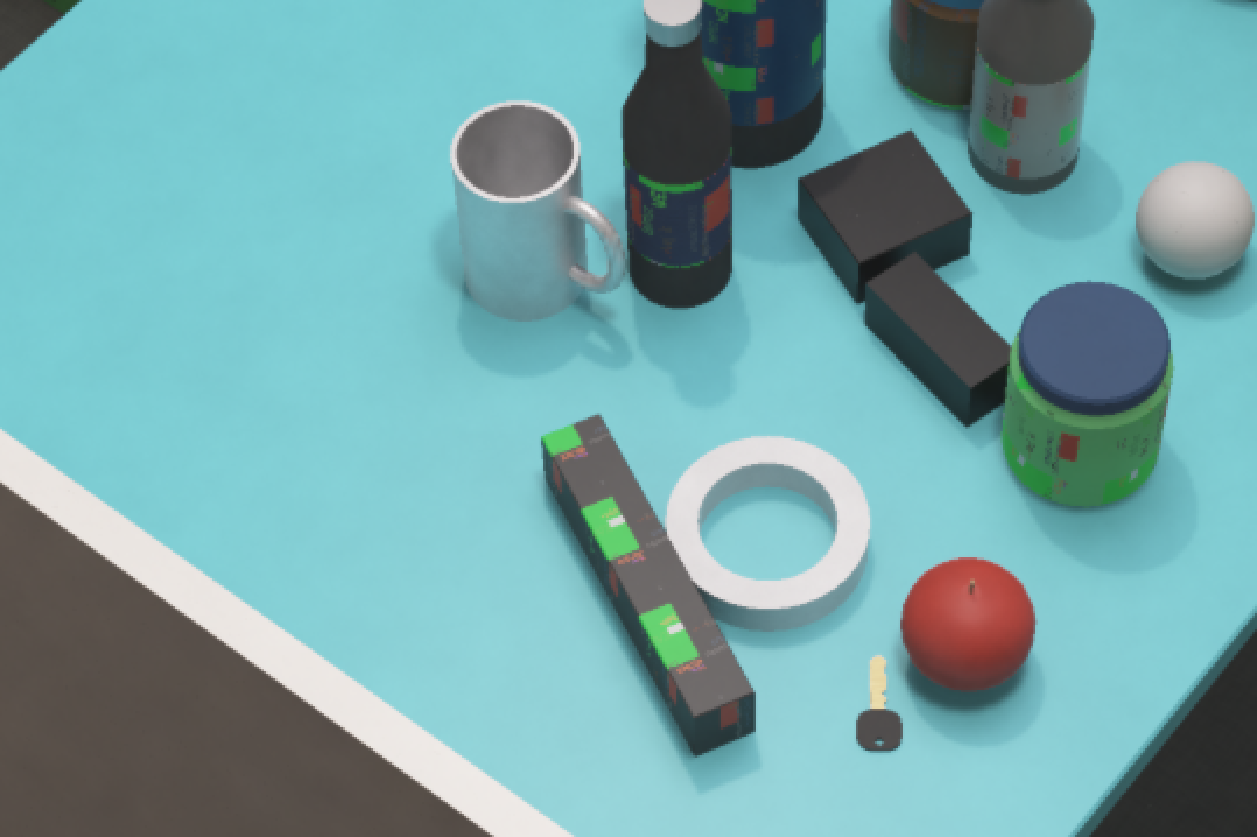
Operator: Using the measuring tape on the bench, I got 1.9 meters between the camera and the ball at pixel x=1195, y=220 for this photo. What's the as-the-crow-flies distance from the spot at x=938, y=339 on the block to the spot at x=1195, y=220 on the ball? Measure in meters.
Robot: 0.16
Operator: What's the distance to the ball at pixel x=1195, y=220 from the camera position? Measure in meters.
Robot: 1.9
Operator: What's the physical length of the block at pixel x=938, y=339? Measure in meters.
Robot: 0.1
